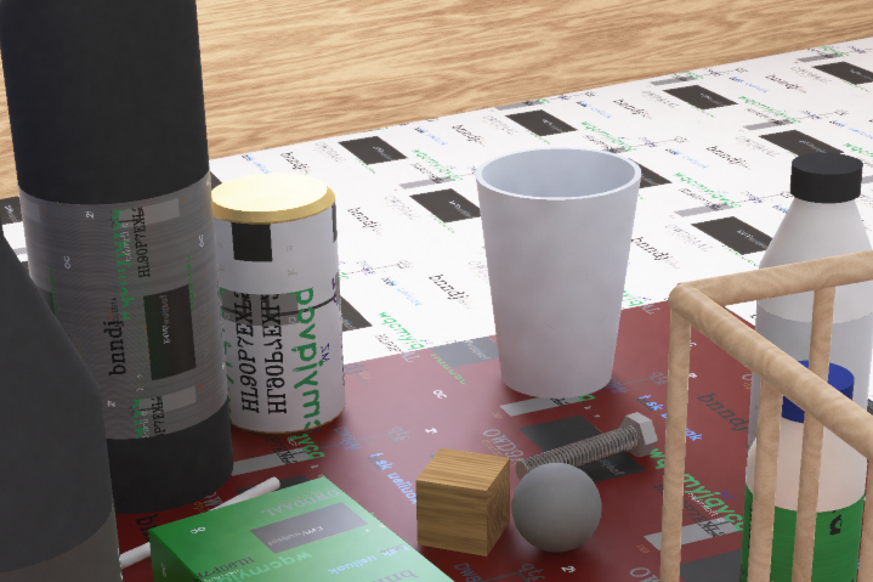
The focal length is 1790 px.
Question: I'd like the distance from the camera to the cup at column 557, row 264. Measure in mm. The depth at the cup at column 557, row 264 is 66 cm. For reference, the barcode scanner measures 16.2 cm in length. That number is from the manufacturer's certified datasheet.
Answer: 660

